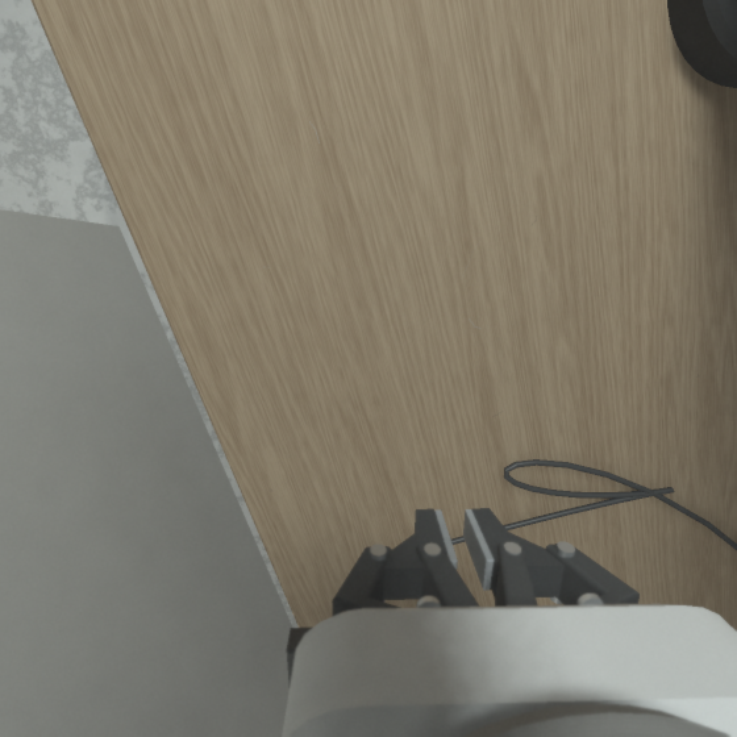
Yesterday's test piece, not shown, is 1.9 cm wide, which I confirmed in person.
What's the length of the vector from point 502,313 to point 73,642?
Roughly 57.2 cm.

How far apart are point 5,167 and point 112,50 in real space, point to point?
Roughly 80.3 cm.

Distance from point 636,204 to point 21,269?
Roughly 66.2 cm.

